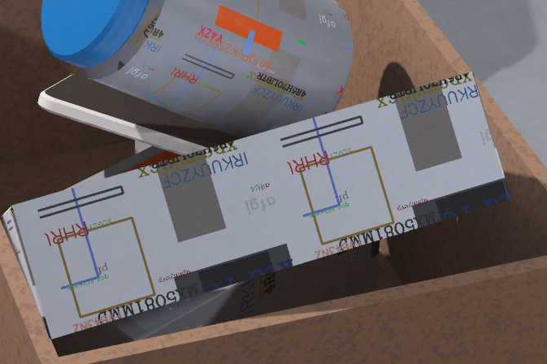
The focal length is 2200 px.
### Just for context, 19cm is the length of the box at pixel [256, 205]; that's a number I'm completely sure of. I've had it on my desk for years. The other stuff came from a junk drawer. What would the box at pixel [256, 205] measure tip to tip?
19cm.

